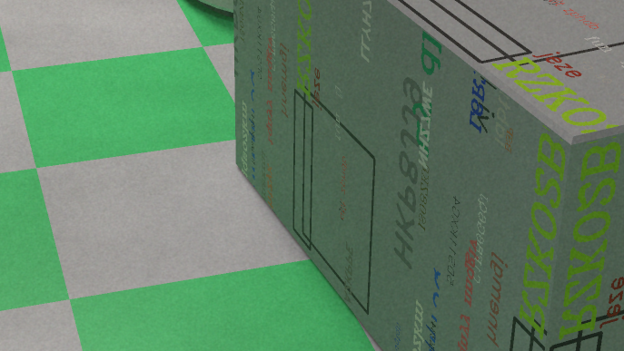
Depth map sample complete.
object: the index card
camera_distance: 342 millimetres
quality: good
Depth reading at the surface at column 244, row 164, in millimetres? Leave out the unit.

317

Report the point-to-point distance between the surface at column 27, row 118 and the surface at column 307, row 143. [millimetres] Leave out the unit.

102

